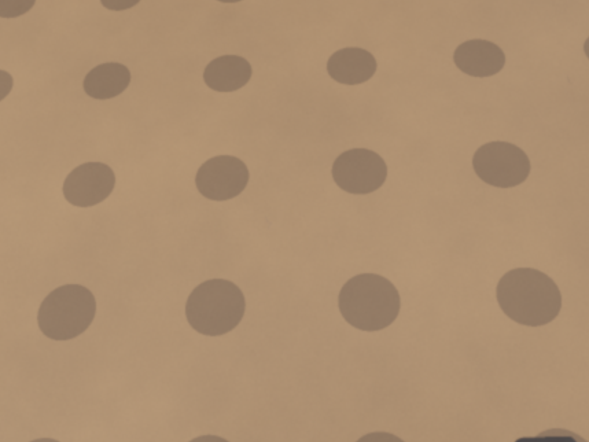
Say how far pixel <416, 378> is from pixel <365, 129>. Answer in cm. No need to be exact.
Pixel <416, 378> and pixel <365, 129> are 10 cm apart.
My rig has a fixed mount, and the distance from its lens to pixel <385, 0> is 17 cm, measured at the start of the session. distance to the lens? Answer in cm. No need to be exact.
The distance between the lens and pixel <385, 0> is 17 cm.
